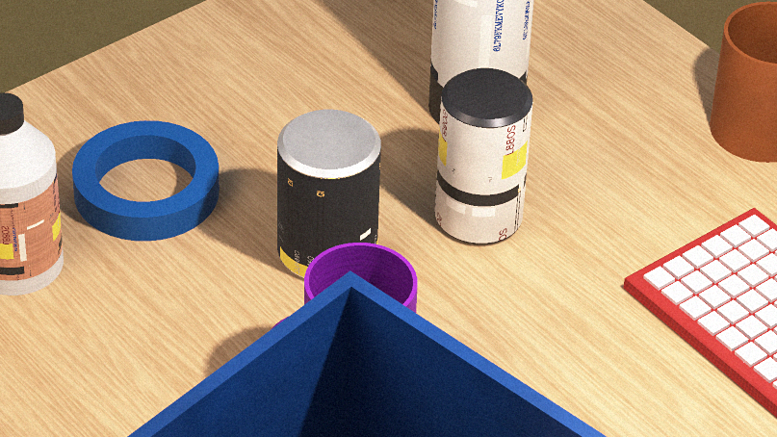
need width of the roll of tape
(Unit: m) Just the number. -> 0.11
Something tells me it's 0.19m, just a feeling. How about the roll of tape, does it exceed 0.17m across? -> No.
